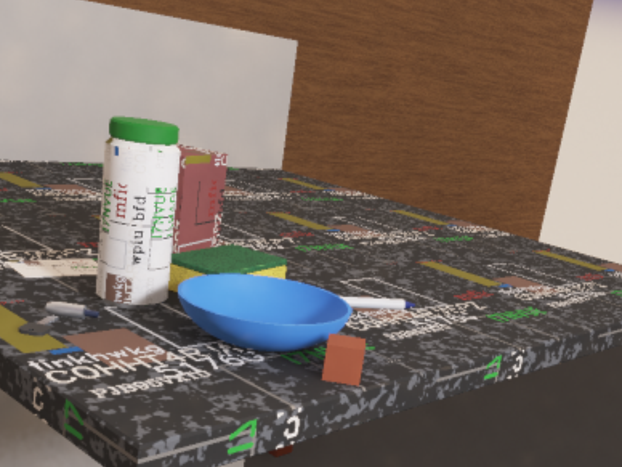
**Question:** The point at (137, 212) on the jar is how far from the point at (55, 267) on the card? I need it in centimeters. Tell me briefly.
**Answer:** About 16 centimeters apart.

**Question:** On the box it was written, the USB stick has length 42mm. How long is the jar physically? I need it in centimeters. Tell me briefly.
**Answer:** Somewhere around 15.4 centimeters.

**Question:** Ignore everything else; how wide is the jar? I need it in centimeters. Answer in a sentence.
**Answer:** That'd be about 5.8 centimeters.

